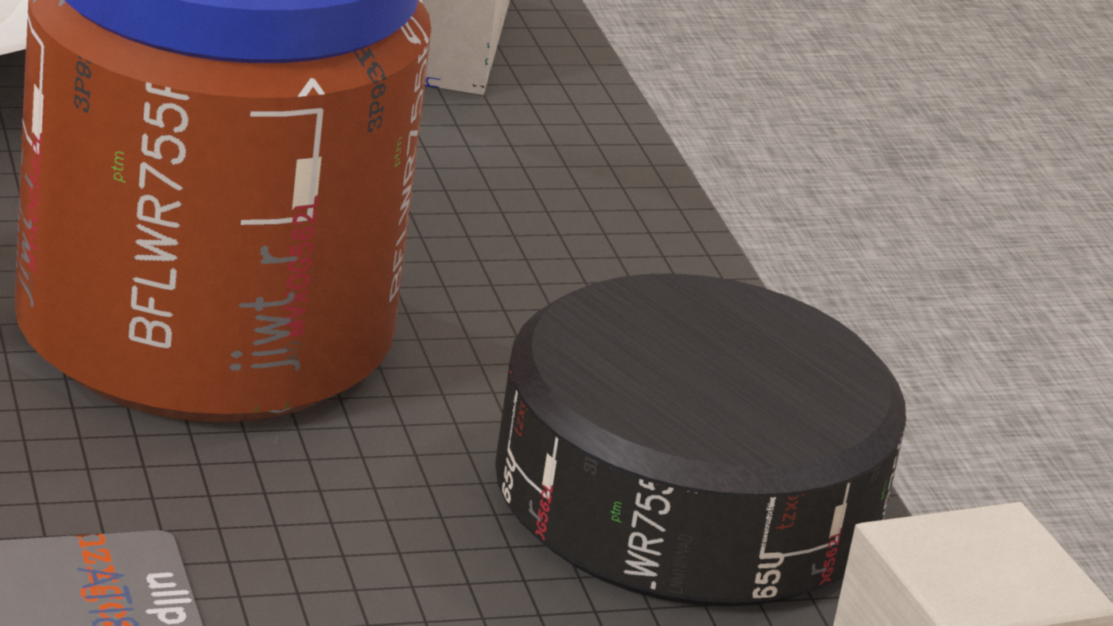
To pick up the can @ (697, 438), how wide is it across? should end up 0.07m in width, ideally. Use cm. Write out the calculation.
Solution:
Depth ≈ 61.6 cm
Edge pixels: (503, 410), (895, 470)
Apparent size = √((895 - 503)² + (470 - 410)²) = 397 px
Focal length ≈ 2940 px
Real size = depth · apparent size / focal length = 61.6 · 397 / 2940 = 8.3 cm
